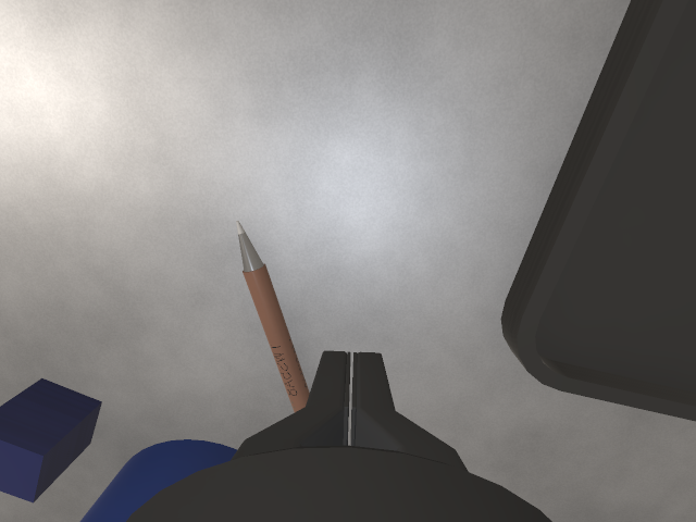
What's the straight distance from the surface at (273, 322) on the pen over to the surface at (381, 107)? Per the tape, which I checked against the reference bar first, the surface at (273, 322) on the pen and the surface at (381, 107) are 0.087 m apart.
0.087 m.
